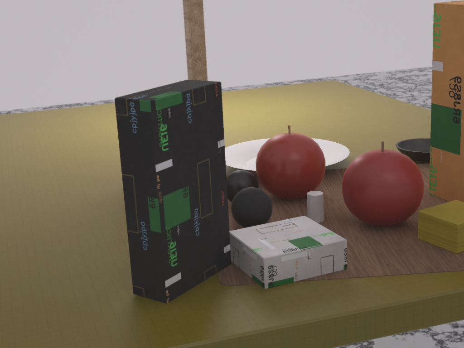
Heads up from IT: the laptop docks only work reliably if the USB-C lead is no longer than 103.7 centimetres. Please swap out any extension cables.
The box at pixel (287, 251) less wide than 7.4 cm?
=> no
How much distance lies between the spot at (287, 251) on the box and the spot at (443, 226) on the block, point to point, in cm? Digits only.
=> 15.8
